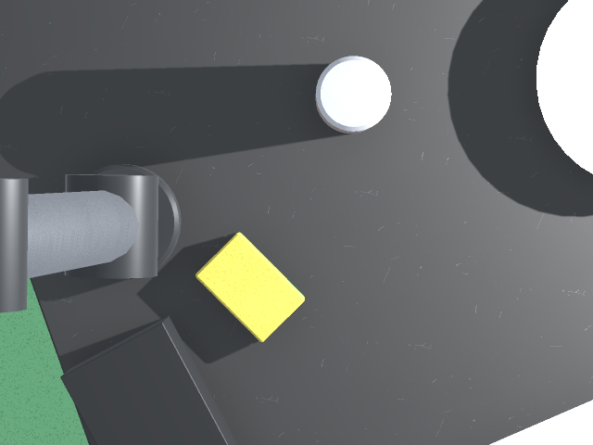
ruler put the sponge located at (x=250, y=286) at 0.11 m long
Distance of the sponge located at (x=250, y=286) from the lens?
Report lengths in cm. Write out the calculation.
True size ≈ 11.0 cm (from the question)
Edges: (216, 253), (284, 320)
Size in pixels = √((284 − 216)² + (320 − 253)²) = 95 px
Focal length ≈ 1820 px
Depth = focal length × true size / size in pixels = 1820 × 11.0 / 95 = 210.7 cm
